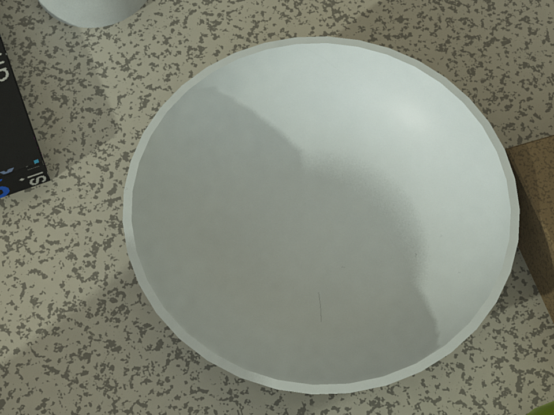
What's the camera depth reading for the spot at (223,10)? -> 42 cm
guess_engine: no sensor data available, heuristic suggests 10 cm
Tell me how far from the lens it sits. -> 42 cm
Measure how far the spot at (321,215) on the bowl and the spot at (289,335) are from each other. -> 4.9 cm
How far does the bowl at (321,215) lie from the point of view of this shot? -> 37.4 cm
